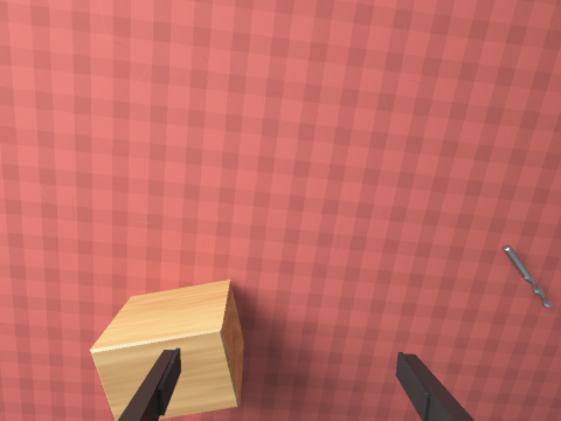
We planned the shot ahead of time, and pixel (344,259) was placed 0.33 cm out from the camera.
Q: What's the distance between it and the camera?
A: That 0.33 cm doesn't fit this picture. I'd estimate 22.4 cm.
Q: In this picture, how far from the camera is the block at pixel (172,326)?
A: Estimated at 17.2 cm.
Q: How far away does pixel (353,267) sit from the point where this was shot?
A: Roughly 22.6 cm from the viewpoint.
